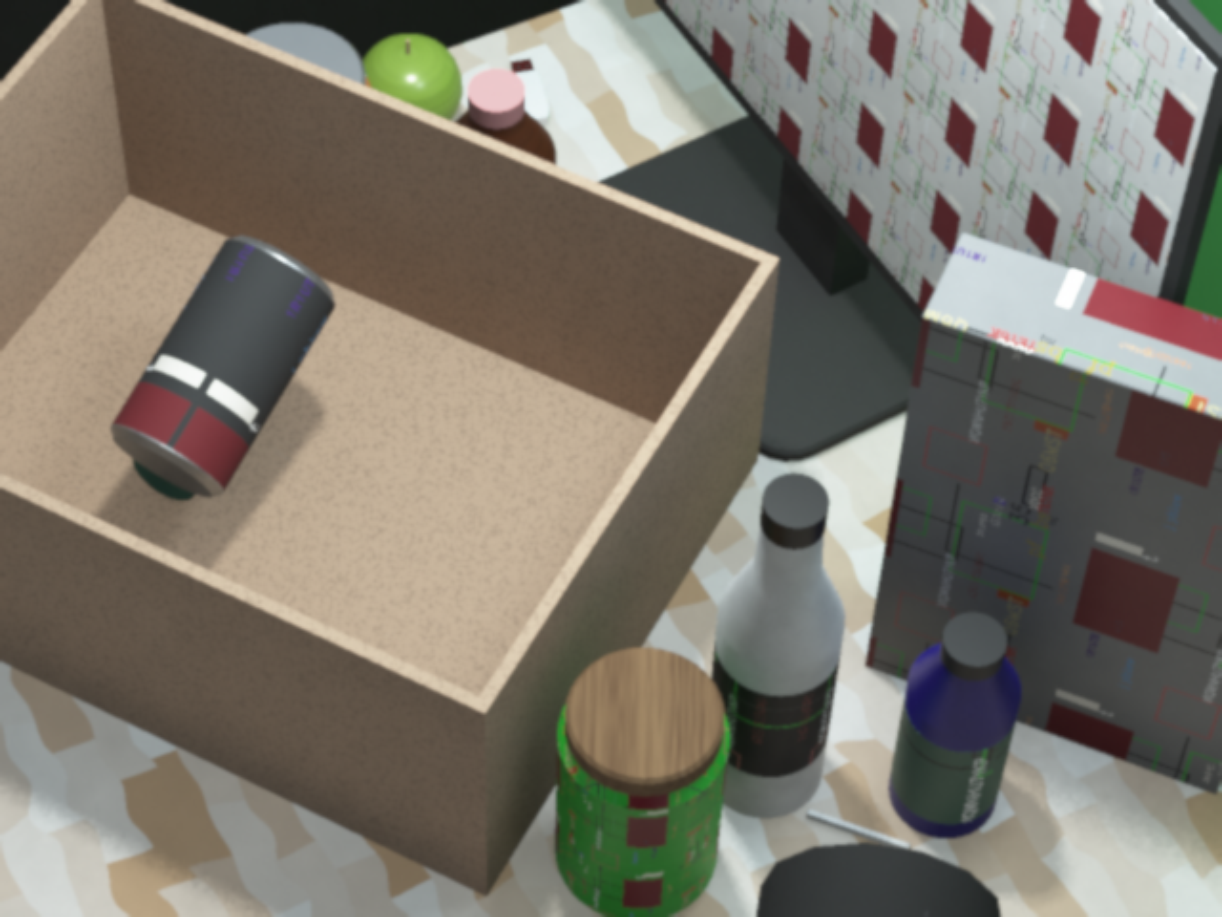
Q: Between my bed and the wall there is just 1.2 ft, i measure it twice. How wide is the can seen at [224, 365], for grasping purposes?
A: Looks like 0.2 ft.
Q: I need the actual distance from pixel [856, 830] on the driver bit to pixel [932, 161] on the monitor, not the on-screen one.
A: Roughly 1.1 ft in a straight line.
